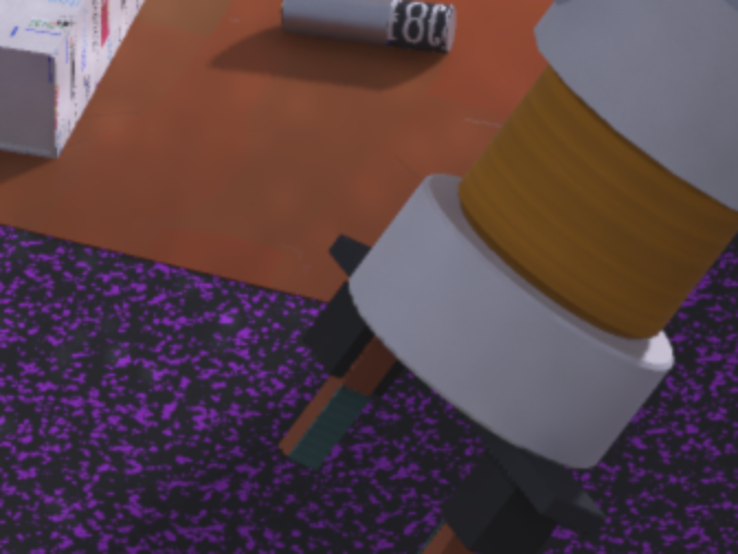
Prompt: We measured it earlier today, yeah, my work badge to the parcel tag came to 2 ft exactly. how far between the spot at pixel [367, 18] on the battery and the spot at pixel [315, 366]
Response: 0.5 ft.

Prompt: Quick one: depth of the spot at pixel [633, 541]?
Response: 5.6 ft.

